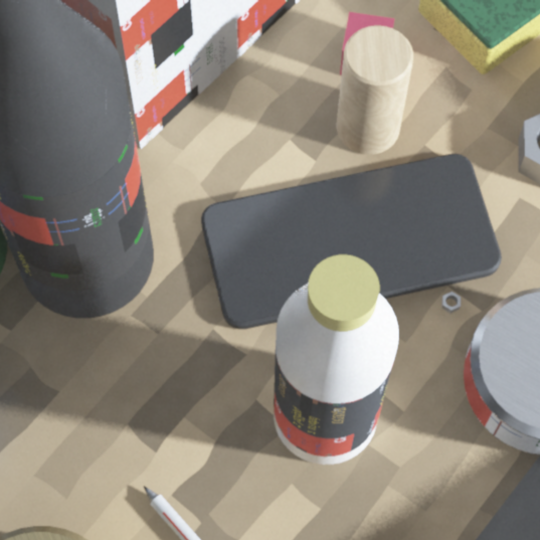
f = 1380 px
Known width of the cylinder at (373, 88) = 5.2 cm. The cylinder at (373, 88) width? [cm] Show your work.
True size ≈ 5.2 cm (as stated)
So the width is 5.2 cm.
